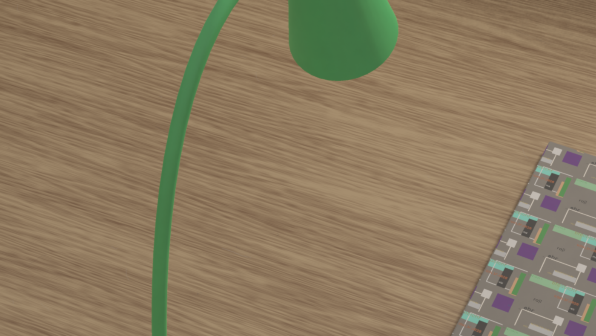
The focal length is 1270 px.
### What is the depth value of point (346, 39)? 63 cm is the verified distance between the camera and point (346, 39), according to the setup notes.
The camera sees point (346, 39) at a depth of 63 cm.

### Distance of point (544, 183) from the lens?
The depth of point (544, 183) is 89.4 cm.

